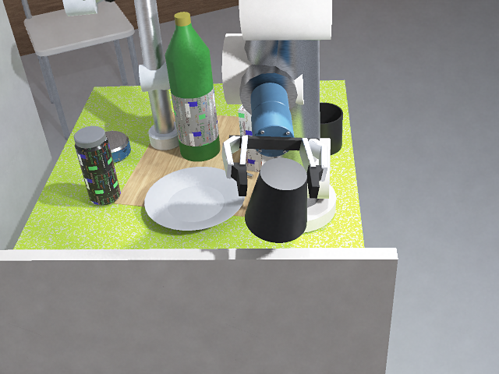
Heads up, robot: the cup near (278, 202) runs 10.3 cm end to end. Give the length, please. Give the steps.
True size ≈ 10.3 cm (as stated)
So the length is 10.3 cm.
